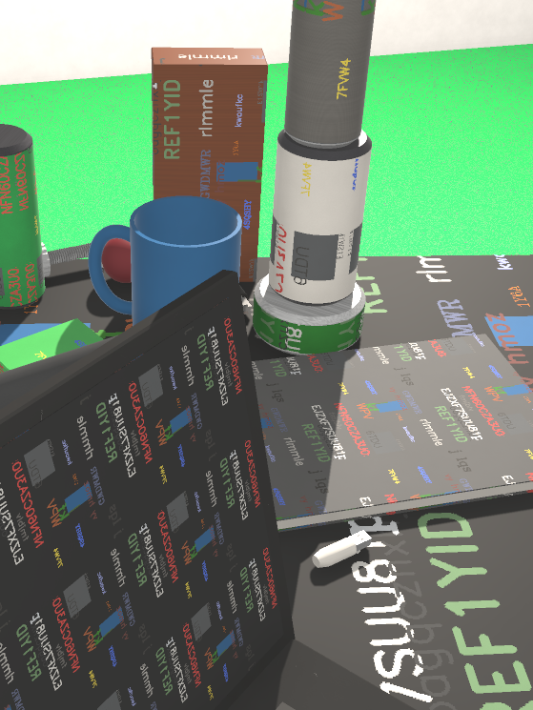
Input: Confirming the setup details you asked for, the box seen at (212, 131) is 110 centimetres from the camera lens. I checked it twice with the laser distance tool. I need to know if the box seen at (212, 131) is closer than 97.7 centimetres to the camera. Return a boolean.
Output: False
